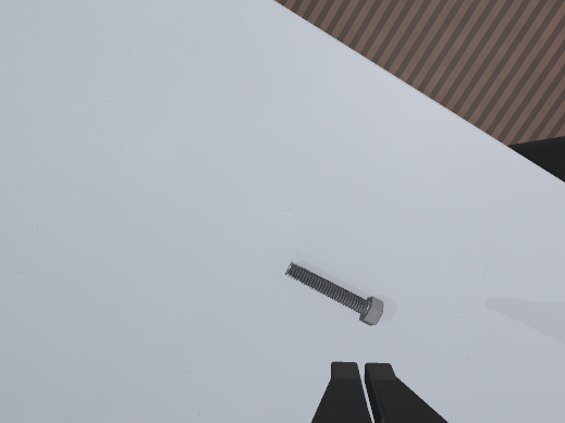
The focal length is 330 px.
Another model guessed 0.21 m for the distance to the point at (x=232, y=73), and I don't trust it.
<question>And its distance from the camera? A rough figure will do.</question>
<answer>Somewhere near 0.25 m.</answer>
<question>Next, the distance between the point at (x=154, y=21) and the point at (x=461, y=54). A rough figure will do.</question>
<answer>The distance is about 0.9 m.</answer>
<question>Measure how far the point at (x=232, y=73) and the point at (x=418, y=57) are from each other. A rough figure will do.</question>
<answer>Somewhere around 0.82 m.</answer>
